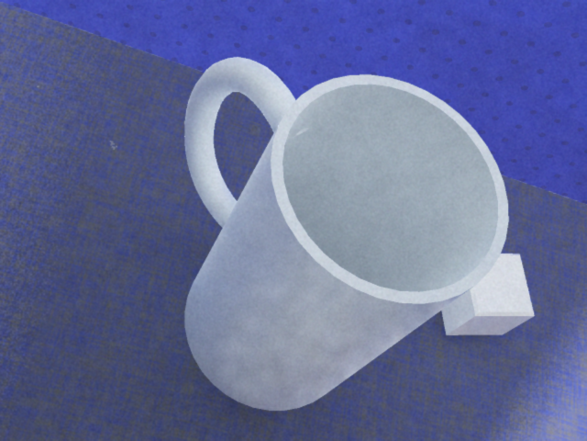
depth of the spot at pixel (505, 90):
823mm
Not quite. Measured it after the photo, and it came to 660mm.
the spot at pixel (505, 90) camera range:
660mm
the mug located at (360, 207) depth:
217mm
